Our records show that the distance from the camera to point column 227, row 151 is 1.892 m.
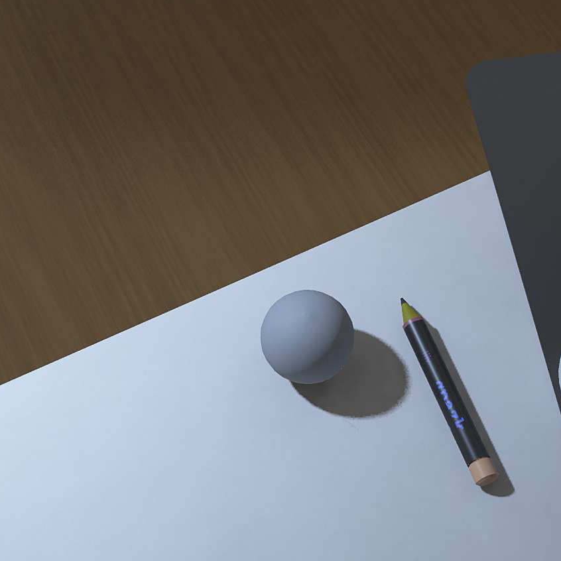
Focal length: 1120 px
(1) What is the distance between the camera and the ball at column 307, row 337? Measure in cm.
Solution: 58.6
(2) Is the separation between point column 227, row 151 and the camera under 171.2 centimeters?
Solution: no
